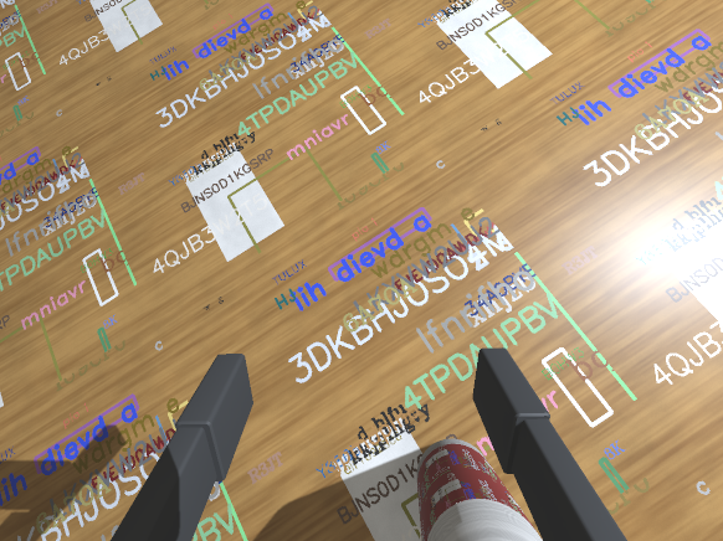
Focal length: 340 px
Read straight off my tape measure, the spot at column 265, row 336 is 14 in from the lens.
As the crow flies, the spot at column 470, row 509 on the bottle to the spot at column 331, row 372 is 7.2 in.
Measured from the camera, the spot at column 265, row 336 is 14 in away.
